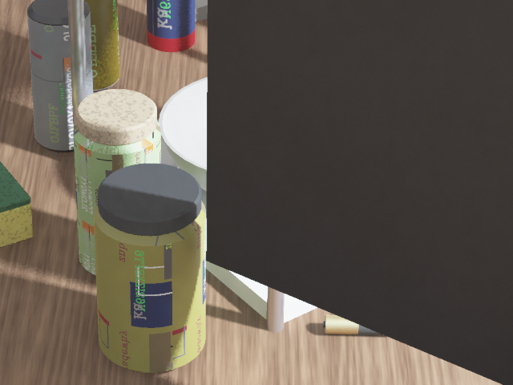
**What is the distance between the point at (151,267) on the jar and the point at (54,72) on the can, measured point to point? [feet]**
It comes to 1ft.

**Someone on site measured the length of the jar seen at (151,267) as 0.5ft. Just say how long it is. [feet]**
0.5ft.

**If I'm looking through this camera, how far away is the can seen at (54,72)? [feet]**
4.8ft from the camera.

